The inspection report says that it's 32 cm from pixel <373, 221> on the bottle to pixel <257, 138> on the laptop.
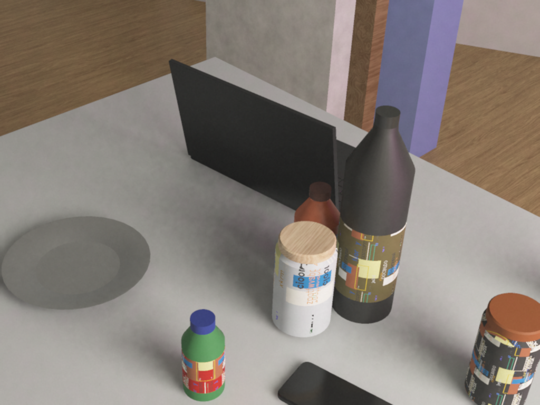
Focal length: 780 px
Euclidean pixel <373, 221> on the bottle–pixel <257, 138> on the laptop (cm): 32
